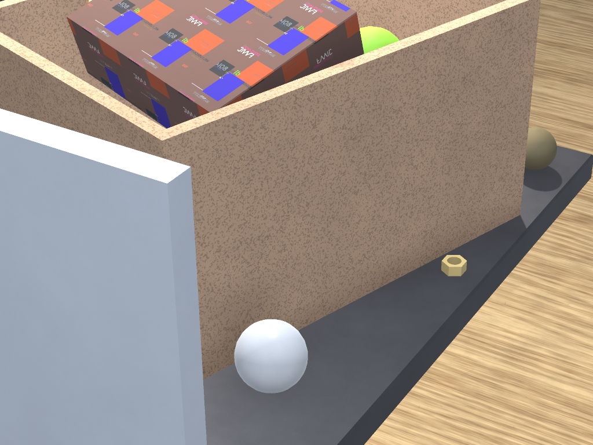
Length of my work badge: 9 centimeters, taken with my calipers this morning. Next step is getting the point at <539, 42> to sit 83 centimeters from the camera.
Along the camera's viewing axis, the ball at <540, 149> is 128 centimeters out.
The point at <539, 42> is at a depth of 319 centimeters.
